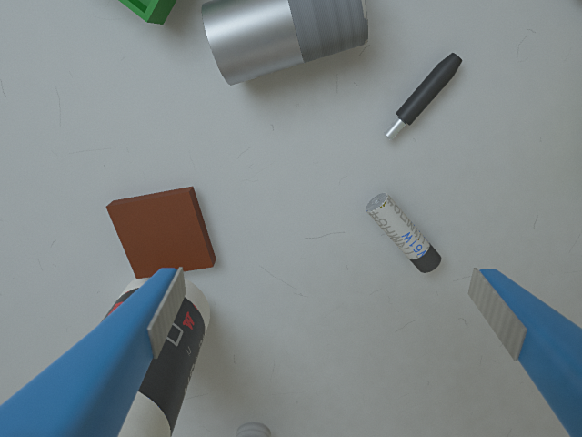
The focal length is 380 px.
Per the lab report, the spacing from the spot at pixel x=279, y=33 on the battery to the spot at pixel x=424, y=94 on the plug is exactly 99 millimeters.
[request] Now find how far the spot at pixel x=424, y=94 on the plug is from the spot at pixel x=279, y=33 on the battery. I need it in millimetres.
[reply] 99
